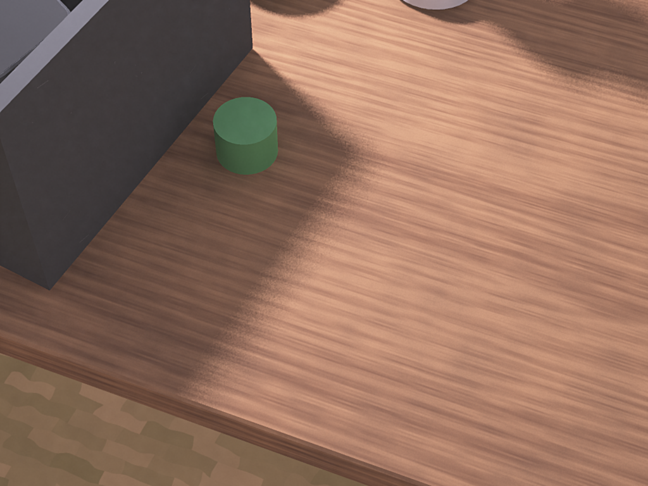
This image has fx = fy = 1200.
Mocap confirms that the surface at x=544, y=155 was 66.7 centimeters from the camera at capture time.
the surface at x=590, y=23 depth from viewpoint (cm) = 72.9
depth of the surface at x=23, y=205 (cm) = 55.7
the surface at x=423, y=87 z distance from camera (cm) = 69.7
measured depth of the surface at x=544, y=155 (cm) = 66.7
